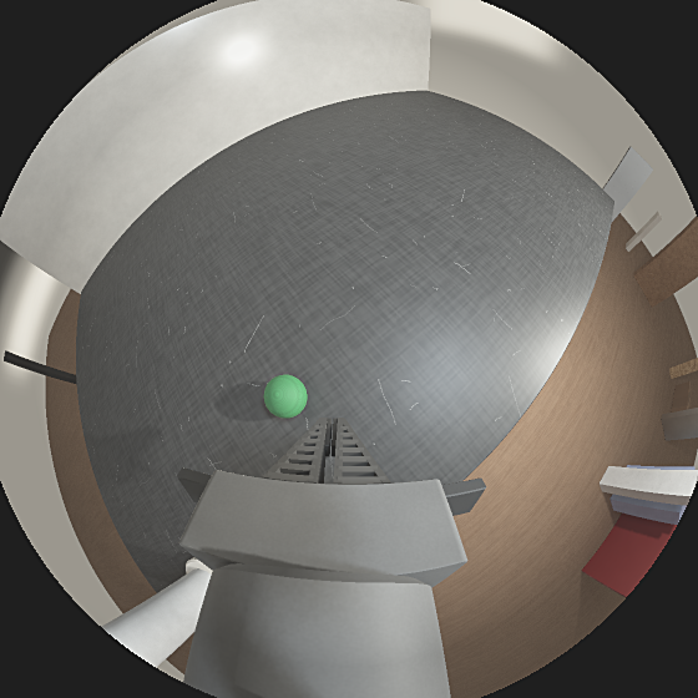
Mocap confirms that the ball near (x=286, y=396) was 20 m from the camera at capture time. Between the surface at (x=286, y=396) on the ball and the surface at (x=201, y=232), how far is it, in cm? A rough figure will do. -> approximately 37 centimetres
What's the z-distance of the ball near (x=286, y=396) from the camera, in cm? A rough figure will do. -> I think there's been a mix-up: it looks like 20 centimetres, not 20 m.
